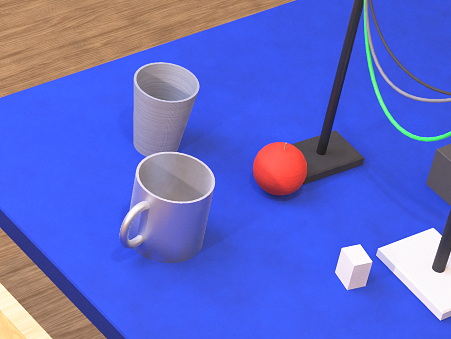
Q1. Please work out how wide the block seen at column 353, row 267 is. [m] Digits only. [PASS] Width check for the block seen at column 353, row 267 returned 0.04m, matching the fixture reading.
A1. 0.04

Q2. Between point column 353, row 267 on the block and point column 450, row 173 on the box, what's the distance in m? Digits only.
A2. 0.24

